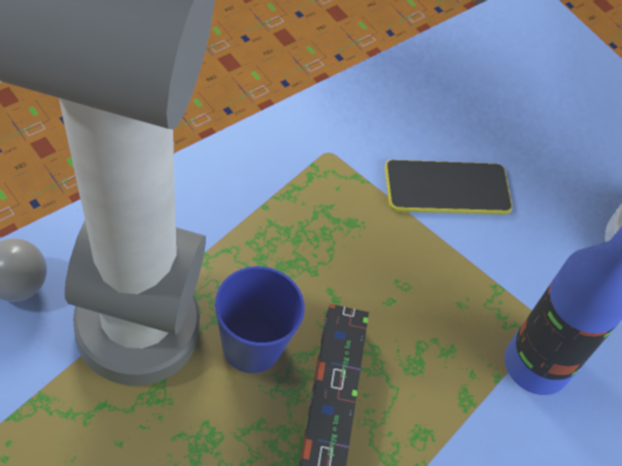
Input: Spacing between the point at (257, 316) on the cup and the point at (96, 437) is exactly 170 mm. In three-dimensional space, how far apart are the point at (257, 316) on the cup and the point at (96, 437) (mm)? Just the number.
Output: 170
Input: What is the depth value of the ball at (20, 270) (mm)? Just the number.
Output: 845
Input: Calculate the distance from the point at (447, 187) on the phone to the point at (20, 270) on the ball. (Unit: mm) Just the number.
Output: 414
